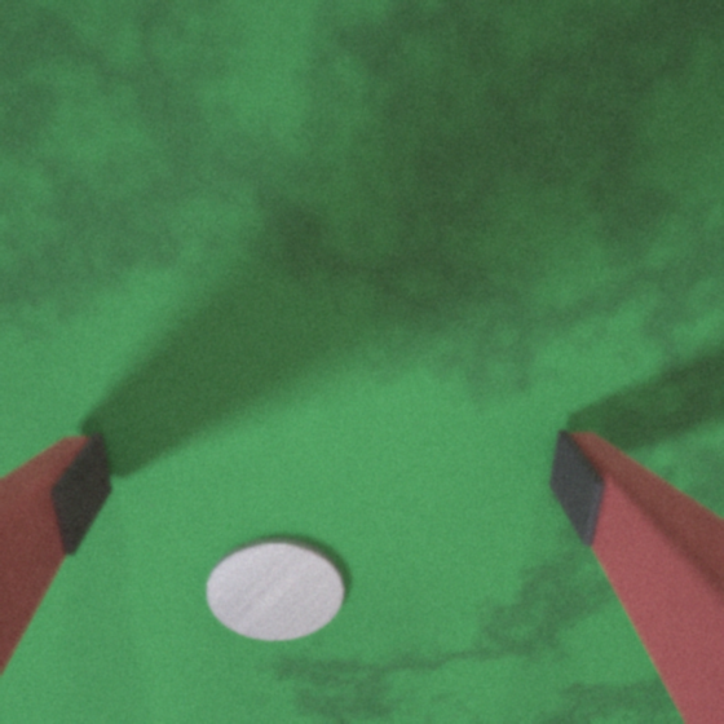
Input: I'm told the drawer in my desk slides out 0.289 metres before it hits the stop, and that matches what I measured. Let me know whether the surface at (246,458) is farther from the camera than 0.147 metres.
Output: no
